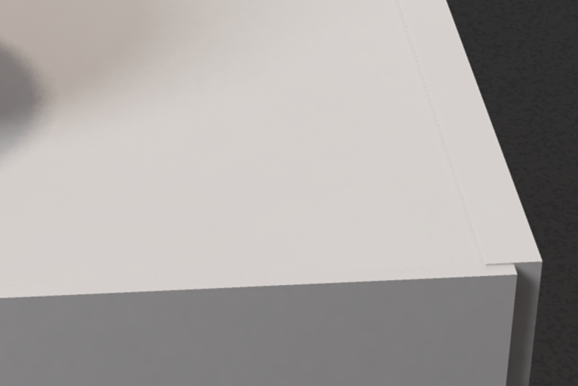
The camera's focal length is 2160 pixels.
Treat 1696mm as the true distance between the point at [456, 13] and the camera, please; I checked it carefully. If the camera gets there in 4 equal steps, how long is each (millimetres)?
424mm
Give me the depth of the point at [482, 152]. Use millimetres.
480mm
